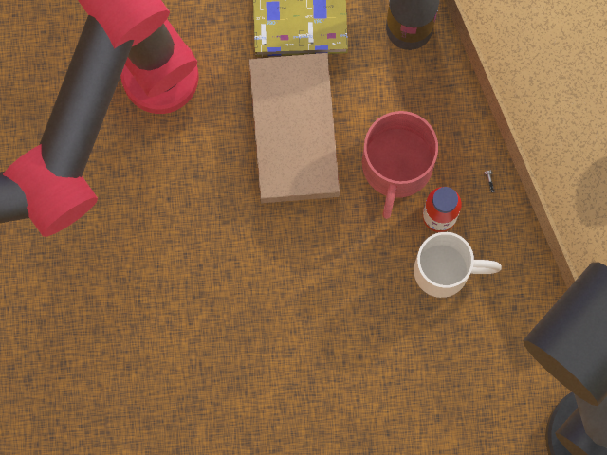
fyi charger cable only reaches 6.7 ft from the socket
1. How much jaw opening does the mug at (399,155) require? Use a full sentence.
Width-wise, the mug at (399,155) comes in at 0.3 ft.
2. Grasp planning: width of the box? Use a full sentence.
The physical width of the box comes out to 0.3 ft.
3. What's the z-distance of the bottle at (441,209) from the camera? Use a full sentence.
The bottle at (441,209) is at a depth of 8.9 ft.
